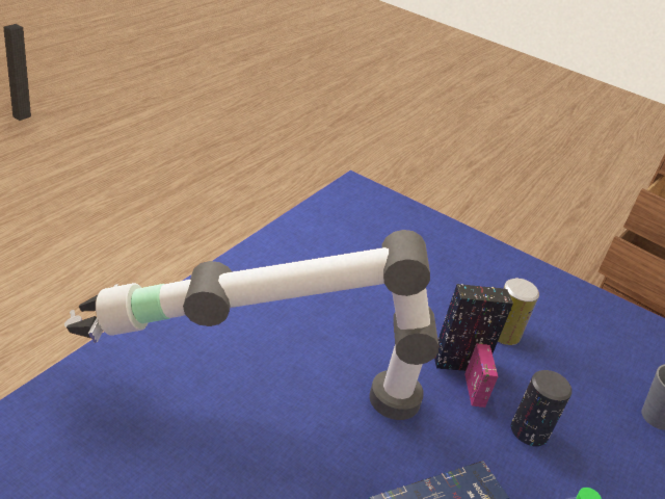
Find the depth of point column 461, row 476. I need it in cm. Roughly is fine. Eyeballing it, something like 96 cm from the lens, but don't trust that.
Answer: Seen from the camera, point column 461, row 476 lies at a depth of 107 cm.
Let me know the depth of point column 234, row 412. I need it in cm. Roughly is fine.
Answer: Point column 234, row 412 is at a depth of 119 cm.
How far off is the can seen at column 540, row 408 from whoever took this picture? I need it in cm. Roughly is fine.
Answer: The can seen at column 540, row 408 sits 118 cm from the camera.
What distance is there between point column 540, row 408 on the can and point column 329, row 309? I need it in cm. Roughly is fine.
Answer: The direct distance between point column 540, row 408 on the can and point column 329, row 309 works out to 45 cm.
